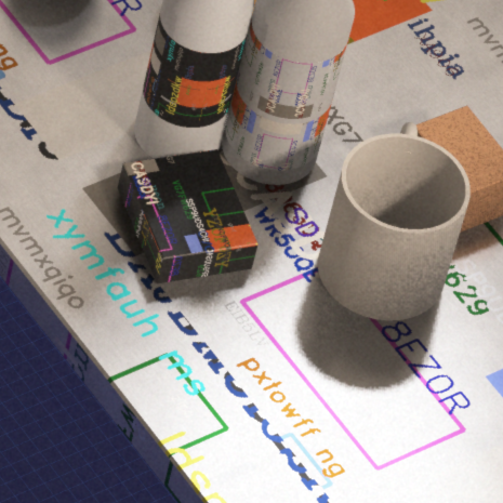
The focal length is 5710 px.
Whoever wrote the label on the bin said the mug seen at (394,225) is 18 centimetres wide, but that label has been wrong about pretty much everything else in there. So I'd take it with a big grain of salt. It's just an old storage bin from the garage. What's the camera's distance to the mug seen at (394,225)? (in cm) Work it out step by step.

Real size ~ 8.5 cm
Edges: (332, 204), (456, 238)
Size in pixels = sqrt((456 - 332)**2 + (238 - 204)**2) = 129 px
Distance = focal length * real size / size in pixels = 5710 * 8.5 / 129 = 376.2 cm
